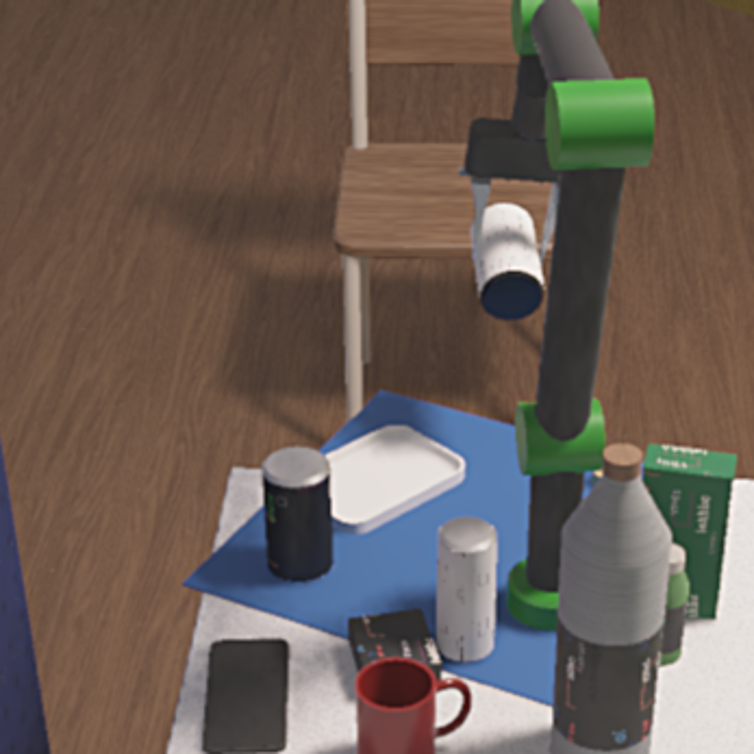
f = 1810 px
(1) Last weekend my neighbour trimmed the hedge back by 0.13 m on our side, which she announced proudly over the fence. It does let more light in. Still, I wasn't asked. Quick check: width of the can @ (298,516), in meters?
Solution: Around 0.06 m, I'd say.
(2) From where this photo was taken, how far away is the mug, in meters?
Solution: It's roughly 1.51 m from the lens.
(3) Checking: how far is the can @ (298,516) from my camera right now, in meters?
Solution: Looks like 1.72 m.
